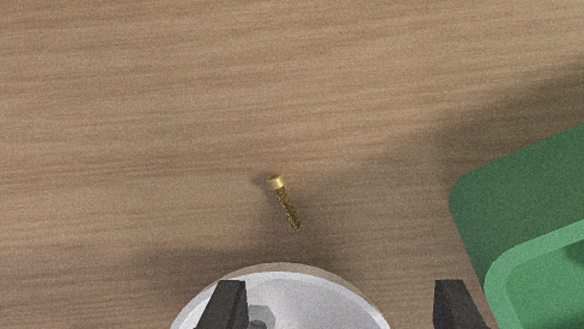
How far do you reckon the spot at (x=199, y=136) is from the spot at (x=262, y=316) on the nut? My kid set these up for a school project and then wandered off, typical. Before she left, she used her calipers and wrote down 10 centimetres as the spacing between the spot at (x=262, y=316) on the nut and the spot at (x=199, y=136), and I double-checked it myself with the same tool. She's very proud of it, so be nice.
Straight line: 10 centimetres.
